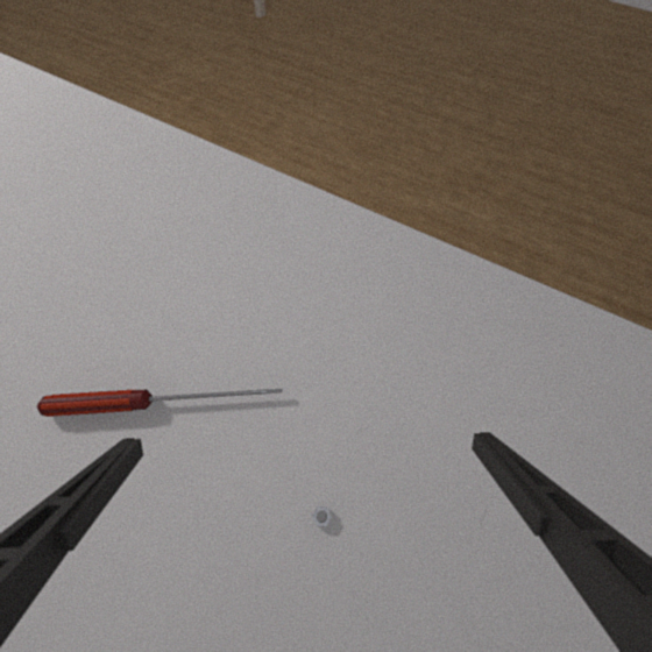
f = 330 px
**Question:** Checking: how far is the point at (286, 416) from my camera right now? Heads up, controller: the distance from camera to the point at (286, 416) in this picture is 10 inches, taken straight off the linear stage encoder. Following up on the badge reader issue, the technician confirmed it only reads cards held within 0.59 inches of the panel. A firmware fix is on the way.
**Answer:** According to the information above, 10 inches.

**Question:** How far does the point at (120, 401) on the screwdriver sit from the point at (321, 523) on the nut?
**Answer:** Straight line: 6.5 inches.

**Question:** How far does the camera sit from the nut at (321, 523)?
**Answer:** 8.6 inches.

